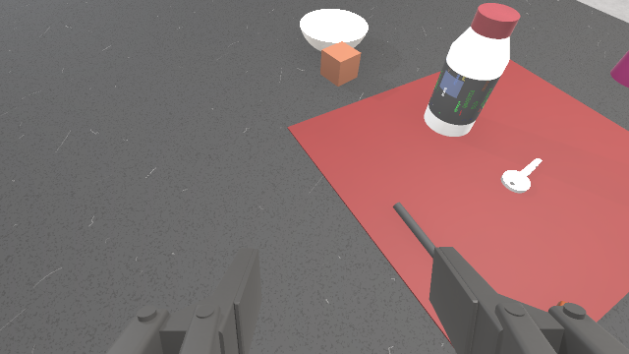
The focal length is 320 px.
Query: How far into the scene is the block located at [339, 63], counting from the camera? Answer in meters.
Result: About 0.331 m.
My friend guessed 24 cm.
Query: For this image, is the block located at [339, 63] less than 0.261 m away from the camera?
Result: no
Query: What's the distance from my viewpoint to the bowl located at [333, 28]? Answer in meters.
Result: About 0.415 m from the camera.
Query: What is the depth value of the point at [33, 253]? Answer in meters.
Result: Looks like 0.223 m.
